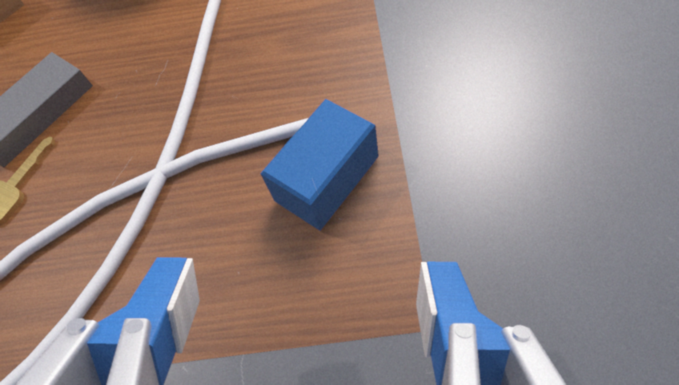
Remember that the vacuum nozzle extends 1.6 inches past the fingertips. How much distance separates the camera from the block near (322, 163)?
8.6 inches

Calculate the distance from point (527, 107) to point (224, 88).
6.2 inches

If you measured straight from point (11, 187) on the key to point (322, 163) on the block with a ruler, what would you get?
6.5 inches

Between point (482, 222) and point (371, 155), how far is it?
2.3 inches

